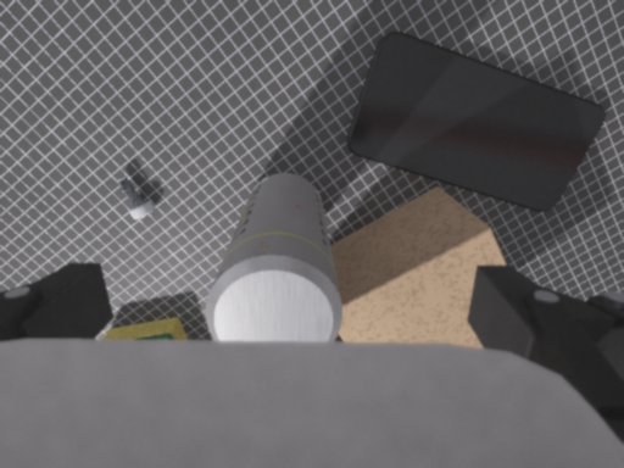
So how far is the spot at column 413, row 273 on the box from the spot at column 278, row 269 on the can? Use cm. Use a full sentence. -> The spot at column 413, row 273 on the box and the spot at column 278, row 269 on the can are 9.2 cm apart.
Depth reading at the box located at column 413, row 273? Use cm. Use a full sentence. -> Along the camera's viewing axis, the box located at column 413, row 273 is 19.7 cm out.
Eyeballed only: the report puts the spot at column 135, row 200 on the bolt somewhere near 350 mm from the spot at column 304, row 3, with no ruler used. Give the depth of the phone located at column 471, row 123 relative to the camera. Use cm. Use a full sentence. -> Along the camera's viewing axis, the phone located at column 471, row 123 is 23.9 cm out.
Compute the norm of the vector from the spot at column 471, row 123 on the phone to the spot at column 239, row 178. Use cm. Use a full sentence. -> From the spot at column 471, row 123 on the phone to the spot at column 239, row 178 it is 15.6 cm.
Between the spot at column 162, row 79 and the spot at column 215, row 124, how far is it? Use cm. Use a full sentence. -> A string stretched from the spot at column 215, row 124 to the spot at column 162, row 79 would measure 4 cm.
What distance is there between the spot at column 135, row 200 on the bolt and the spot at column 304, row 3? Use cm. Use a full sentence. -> The vector from the spot at column 135, row 200 on the bolt to the spot at column 304, row 3 has a length of 16.2 cm.
